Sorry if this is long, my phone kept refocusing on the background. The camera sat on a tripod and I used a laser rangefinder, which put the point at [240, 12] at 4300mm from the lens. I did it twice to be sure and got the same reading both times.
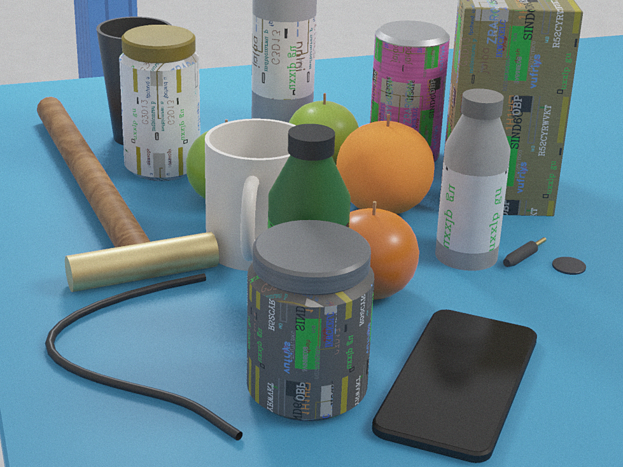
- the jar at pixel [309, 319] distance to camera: 666mm
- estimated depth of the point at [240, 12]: 4300mm
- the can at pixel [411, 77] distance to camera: 998mm
